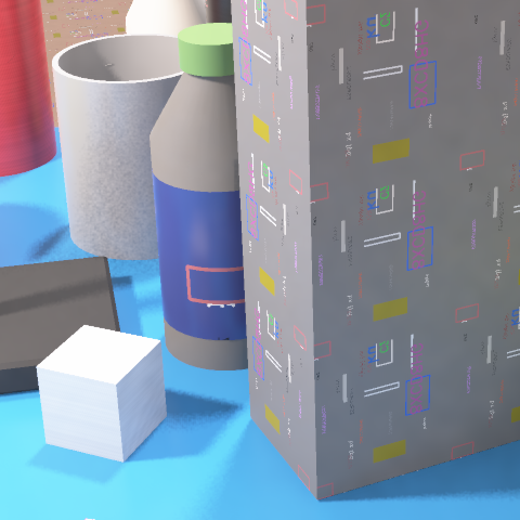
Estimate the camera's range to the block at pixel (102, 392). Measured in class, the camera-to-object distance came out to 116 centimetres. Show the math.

Depth ≈ 116.0 cm (given)
There's nothing to calculate: the depth is 116.0 cm.
